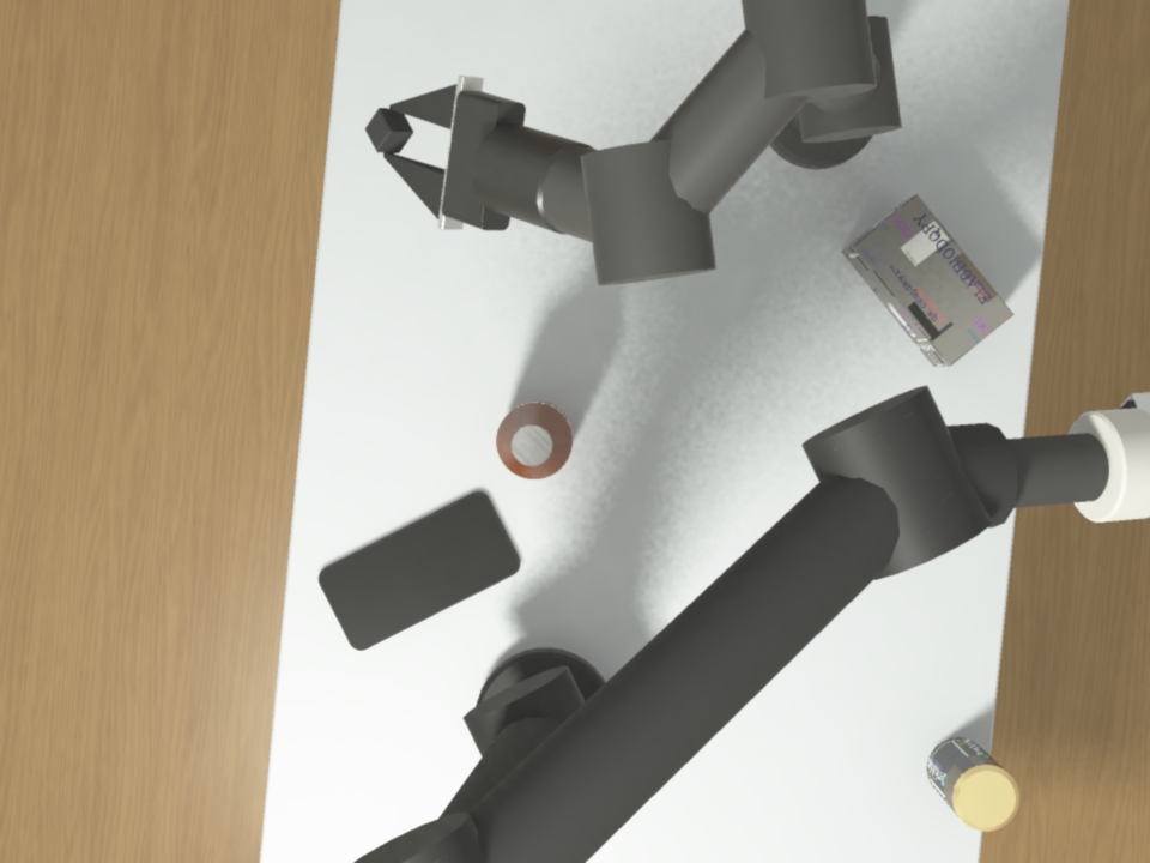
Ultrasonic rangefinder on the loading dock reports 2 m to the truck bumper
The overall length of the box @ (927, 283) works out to 0.13 m.
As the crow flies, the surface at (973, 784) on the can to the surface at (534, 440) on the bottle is 0.45 m.
